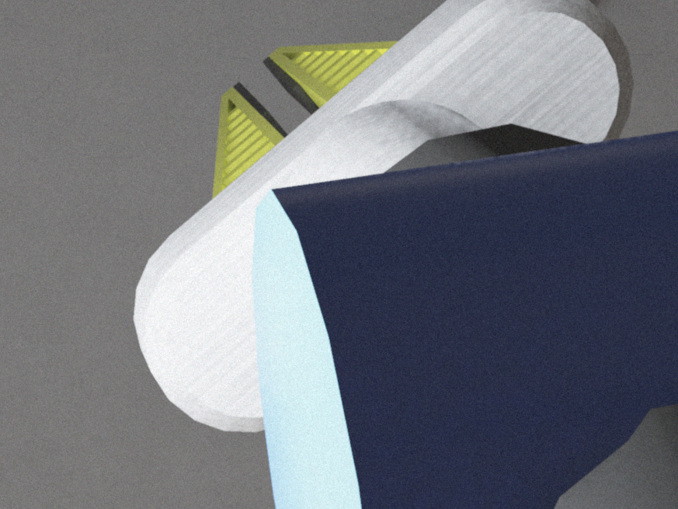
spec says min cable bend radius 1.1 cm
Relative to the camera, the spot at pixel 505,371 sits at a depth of 28.6 cm.
